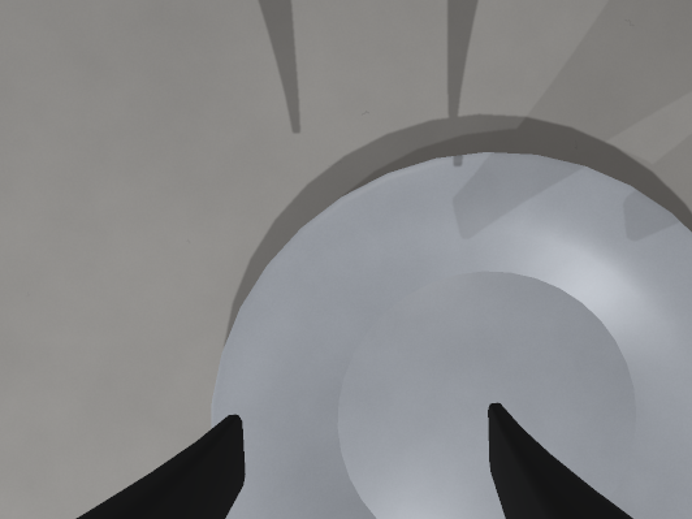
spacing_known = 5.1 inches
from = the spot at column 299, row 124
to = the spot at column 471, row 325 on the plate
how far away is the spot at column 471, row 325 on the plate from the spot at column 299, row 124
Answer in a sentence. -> I get 5.1 inches.
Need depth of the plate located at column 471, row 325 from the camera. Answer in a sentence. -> The depth is 10.2 inches.
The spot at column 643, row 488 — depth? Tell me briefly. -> Depth: 10 inches.
